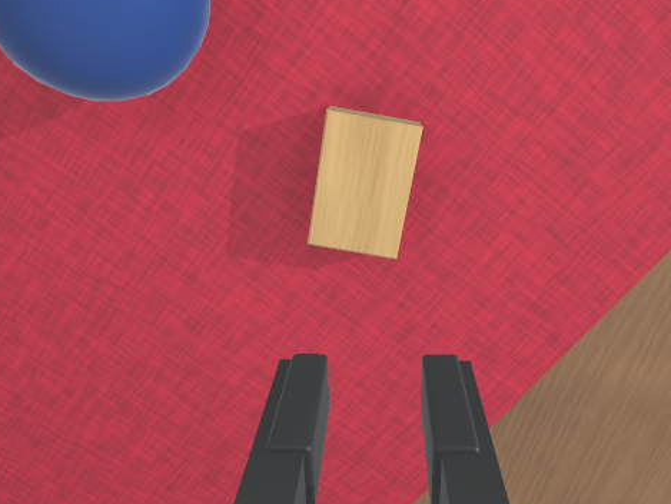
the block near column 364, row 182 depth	8.4 inches
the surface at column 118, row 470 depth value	11.2 inches
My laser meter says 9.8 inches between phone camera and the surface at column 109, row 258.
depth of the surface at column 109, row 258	9.8 inches
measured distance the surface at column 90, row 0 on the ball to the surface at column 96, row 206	4 inches
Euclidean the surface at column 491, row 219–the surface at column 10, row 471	9.9 inches
